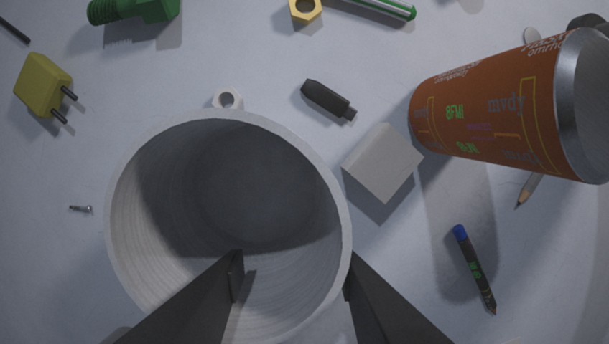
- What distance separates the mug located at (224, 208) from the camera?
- Around 0.196m.
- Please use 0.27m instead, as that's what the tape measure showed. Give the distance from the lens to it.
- 0.27m.
